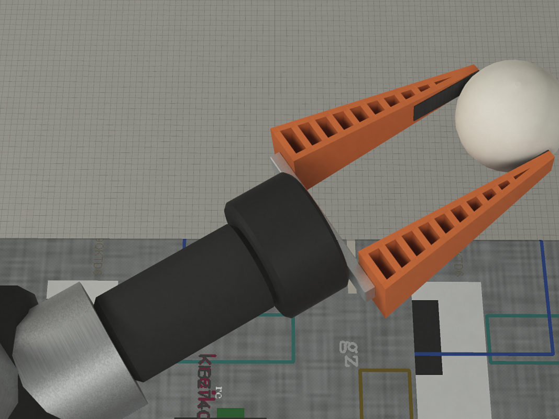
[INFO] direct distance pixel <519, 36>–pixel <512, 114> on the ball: 112.5cm.
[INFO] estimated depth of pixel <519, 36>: 158.9cm.
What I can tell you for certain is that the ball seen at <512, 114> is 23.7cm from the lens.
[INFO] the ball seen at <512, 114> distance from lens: 23.7cm.
